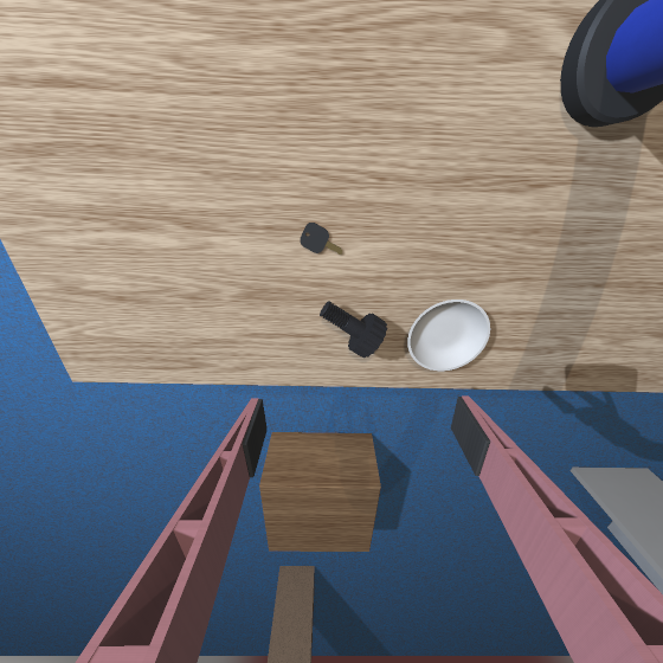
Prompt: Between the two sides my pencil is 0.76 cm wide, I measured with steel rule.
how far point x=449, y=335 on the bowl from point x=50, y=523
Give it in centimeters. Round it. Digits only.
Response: 280

